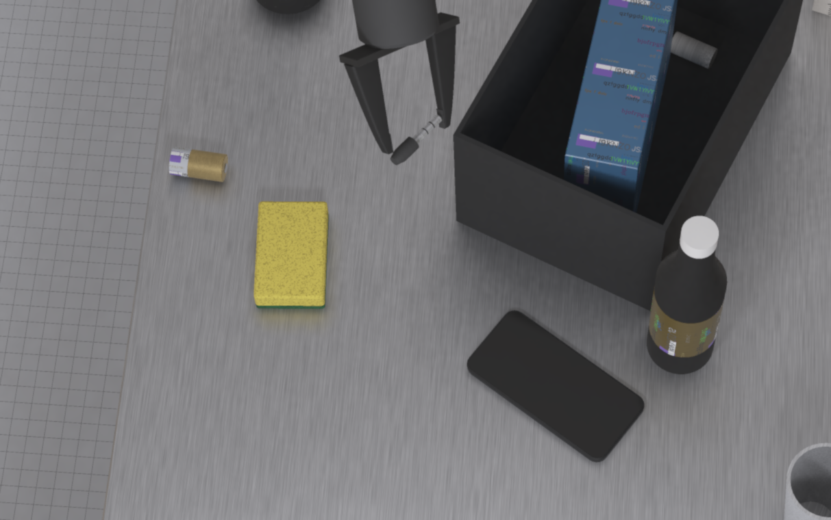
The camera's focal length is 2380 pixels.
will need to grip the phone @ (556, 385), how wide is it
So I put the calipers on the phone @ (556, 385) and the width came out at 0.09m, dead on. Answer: 0.09m
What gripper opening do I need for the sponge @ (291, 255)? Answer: Approximately 0.08m
